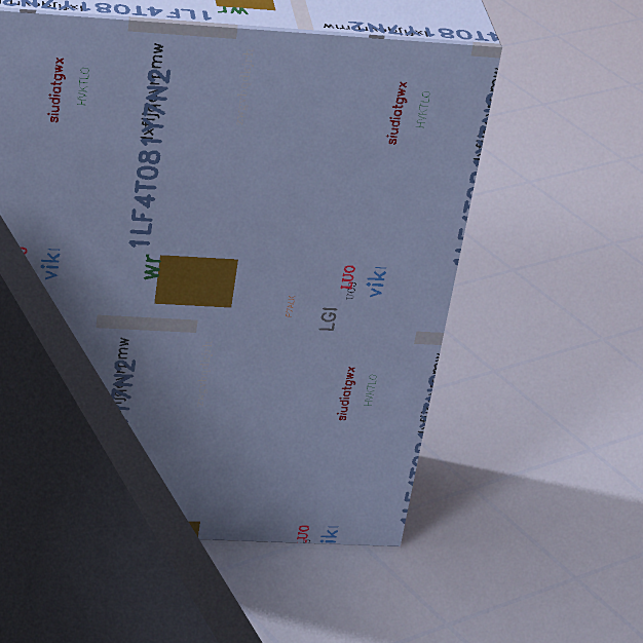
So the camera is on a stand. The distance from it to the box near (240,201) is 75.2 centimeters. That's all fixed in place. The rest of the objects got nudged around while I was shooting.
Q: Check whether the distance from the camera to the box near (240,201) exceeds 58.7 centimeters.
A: Yes.
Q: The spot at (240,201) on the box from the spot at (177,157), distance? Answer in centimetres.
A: 2.6 centimeters.
